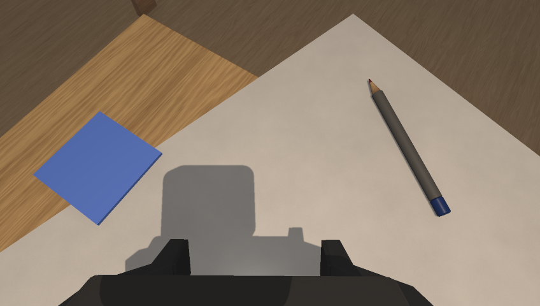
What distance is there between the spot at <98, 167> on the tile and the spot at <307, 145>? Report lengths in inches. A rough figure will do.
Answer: 7 inches
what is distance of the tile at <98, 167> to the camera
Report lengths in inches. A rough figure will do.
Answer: 10 inches
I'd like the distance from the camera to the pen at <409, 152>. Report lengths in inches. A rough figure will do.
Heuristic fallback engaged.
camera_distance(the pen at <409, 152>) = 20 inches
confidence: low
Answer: 11 inches
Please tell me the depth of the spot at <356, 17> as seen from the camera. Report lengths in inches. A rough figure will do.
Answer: 14 inches
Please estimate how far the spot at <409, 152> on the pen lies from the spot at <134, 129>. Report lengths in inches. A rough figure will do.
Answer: 9 inches
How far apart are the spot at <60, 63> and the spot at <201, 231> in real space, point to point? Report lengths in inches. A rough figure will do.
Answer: 58 inches
